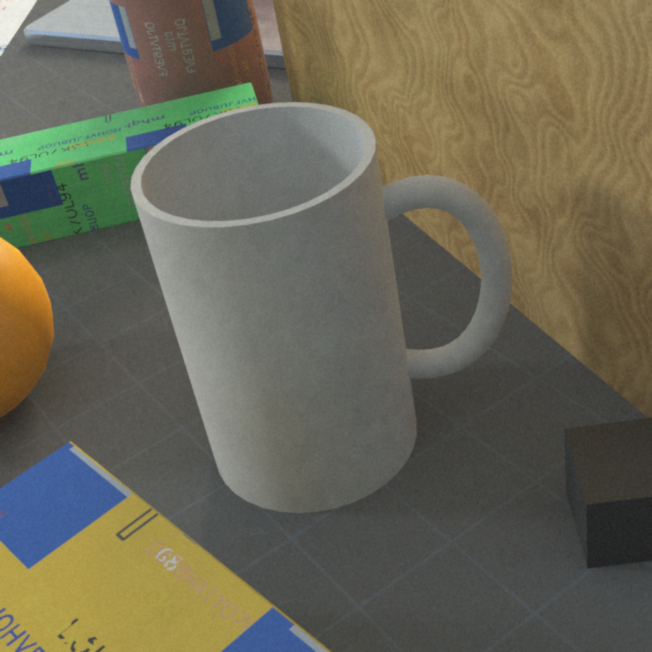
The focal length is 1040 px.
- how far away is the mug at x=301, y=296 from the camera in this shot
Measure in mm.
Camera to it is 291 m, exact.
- Roughly 291 millimetres. The 291 m figure must have the wrong number or unit.
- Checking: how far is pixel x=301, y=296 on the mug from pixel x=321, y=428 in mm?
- around 49 millimetres
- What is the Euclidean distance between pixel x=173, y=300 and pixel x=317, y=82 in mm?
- around 237 millimetres
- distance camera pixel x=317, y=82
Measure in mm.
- around 513 millimetres
